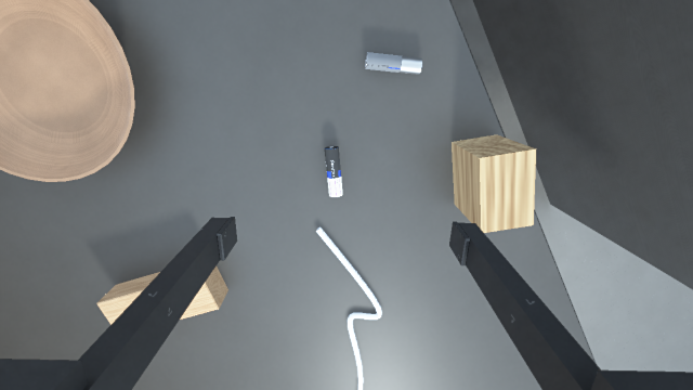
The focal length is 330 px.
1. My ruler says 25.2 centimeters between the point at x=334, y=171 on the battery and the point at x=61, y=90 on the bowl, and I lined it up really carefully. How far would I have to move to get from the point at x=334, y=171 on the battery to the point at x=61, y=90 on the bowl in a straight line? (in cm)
25.2 centimeters
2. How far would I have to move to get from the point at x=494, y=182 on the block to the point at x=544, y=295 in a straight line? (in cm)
20.8 centimeters
